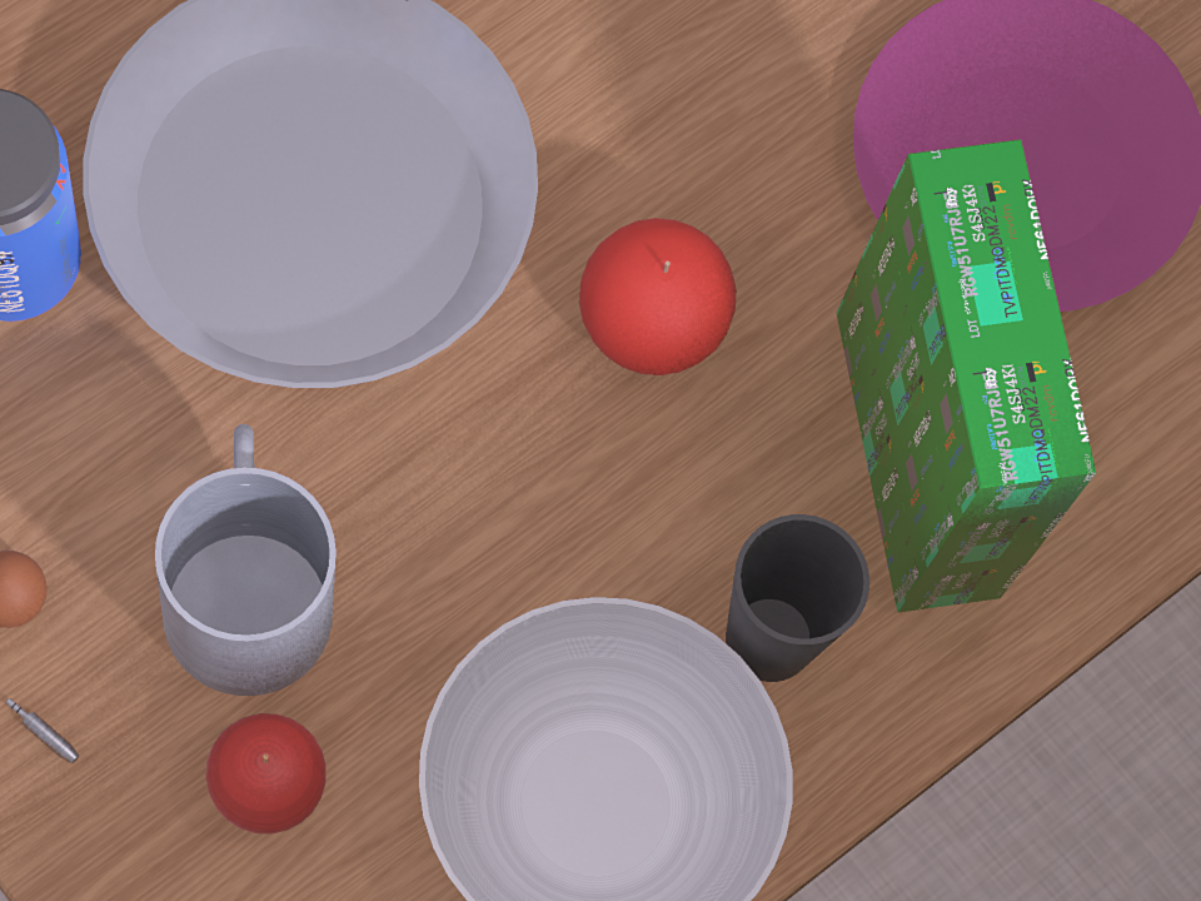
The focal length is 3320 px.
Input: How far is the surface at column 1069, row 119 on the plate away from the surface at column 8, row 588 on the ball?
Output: About 0.63m.
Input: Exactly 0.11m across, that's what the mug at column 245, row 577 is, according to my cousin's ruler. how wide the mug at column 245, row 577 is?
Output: 0.11m.
